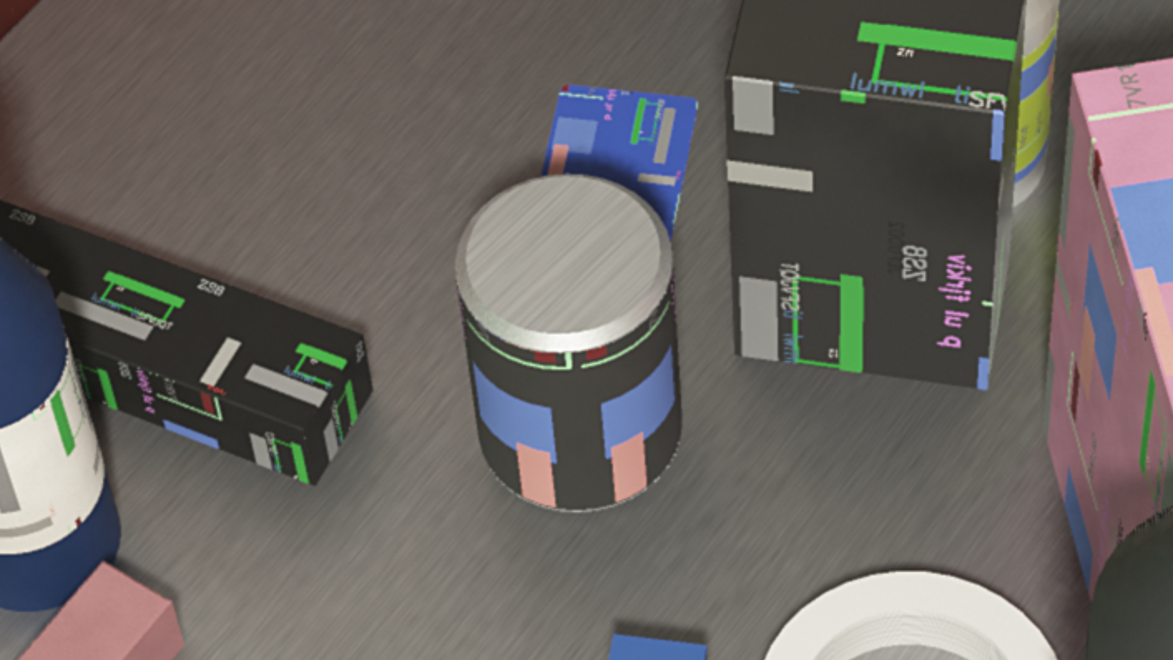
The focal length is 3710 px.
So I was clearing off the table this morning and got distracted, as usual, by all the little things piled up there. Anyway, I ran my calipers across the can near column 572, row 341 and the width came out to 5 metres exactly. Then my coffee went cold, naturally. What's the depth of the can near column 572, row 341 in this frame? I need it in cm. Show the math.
5 metres can't be right, so I'll go by the picture.
True span: about 7.2 cm
Edges: (468, 350), (676, 334)
Span in pixels = sqrt((676 - 468)^2 + (350 - 334)^2) = 209 px
Depth = focal length * true span / span in pixels = 3710 * 7.2 / 209 = 127.8 cm
